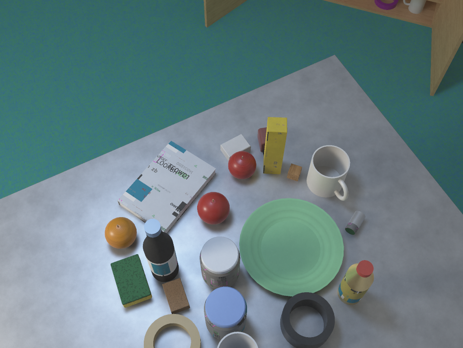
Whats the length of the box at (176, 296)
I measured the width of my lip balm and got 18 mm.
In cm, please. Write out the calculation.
Depth ≈ 116.5 cm
Opposite edges: (171, 281), (181, 310)
Apparent span = √((181 − 171)² + (310 − 281)²) = 31 px
Focal length ≈ 560 px
Actual span = depth × apparent span / focal length = 116.5 × 31 / 560 = 6.4 cm
